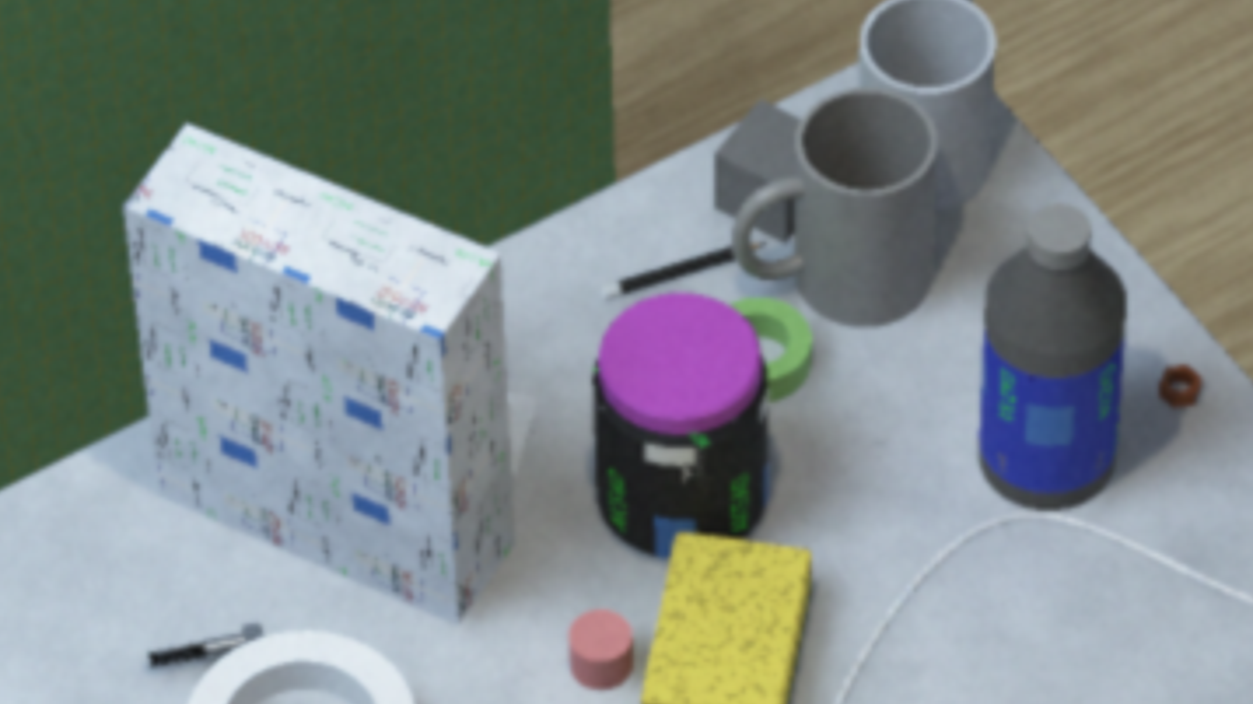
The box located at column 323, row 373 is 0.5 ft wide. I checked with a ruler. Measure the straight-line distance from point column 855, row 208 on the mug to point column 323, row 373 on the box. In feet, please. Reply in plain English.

I get 0.8 ft.

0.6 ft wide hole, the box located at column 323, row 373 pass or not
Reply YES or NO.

YES

